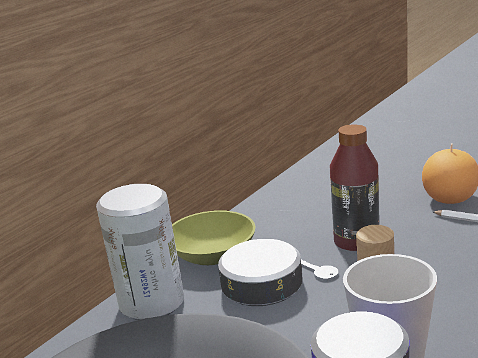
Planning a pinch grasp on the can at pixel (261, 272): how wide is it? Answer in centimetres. about 8.2 centimeters
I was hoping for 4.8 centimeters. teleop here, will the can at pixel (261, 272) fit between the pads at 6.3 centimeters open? no
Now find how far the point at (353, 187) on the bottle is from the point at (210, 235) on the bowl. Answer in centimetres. about 18.6 centimeters
